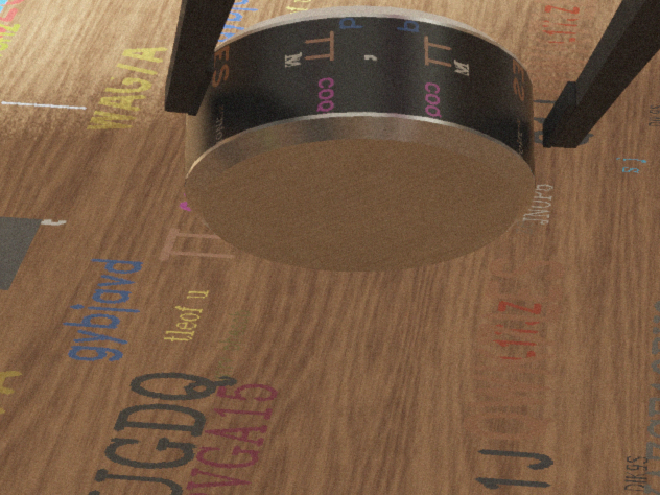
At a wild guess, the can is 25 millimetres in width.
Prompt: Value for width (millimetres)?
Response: ~83mm.

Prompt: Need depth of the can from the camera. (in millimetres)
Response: ~889mm.

